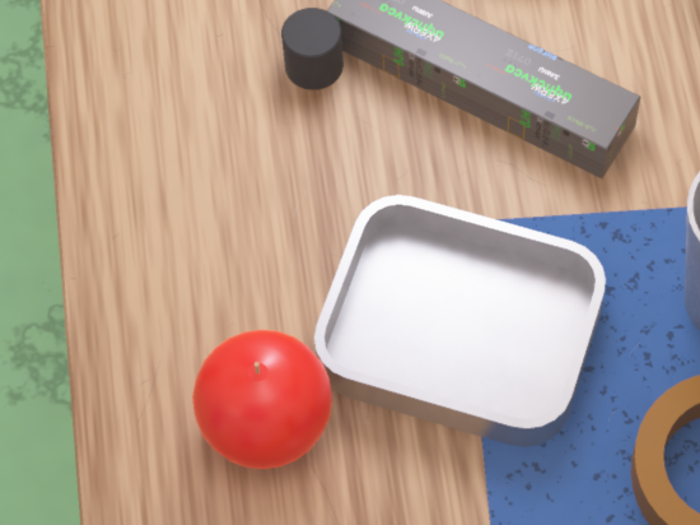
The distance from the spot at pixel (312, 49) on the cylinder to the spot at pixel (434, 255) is 0.15m.
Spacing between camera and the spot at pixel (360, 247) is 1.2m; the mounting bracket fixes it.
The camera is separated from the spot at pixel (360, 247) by 1.2m.
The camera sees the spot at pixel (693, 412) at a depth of 1.14m.
